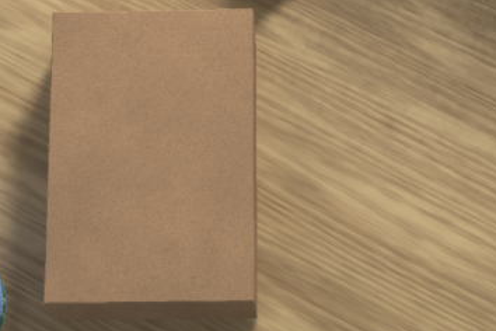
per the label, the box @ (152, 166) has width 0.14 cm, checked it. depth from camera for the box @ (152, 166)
Somewhere near 1.26 m.

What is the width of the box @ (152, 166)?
It looks closer to 0.14 m, so I'd double-check that 0.14 cm.

